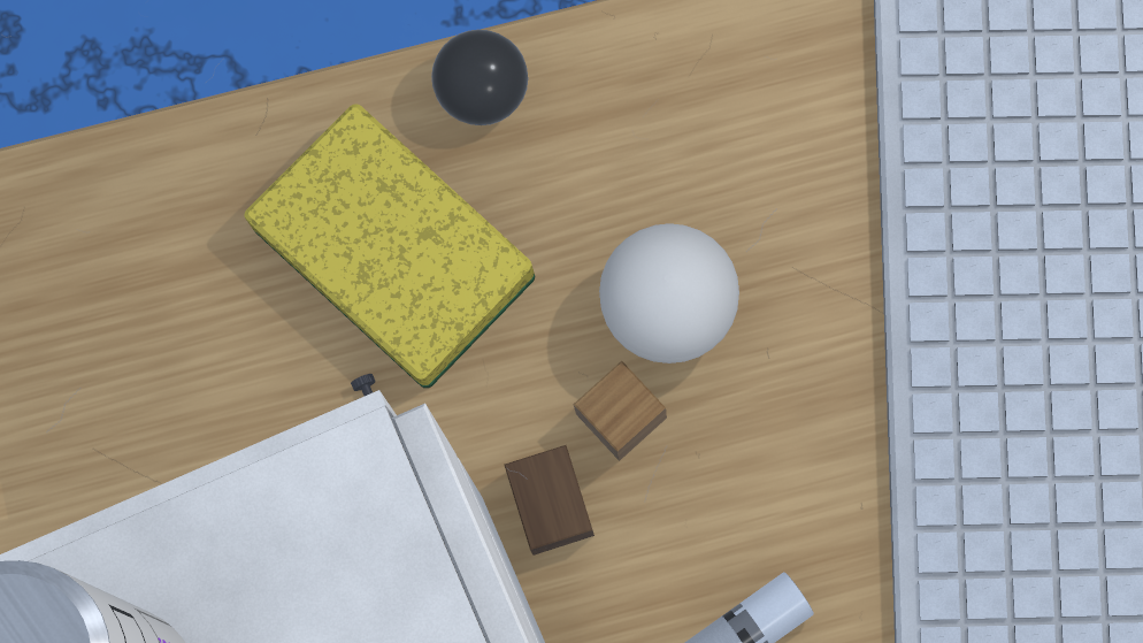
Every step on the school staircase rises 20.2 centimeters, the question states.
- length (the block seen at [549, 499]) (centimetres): 3.9
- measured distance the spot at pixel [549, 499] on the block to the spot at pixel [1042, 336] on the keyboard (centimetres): 21.3
